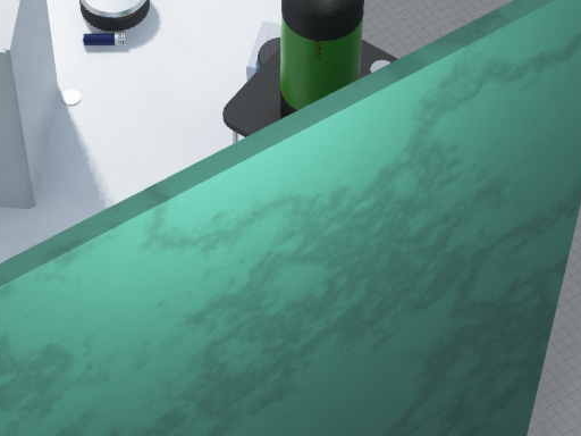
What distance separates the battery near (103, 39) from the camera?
about 2.36 m

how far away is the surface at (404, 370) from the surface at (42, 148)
about 0.49 m

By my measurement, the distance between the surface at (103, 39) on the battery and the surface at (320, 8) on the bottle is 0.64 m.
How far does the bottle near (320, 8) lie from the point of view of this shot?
about 1.79 m

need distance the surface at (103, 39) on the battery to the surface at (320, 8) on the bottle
0.64 m

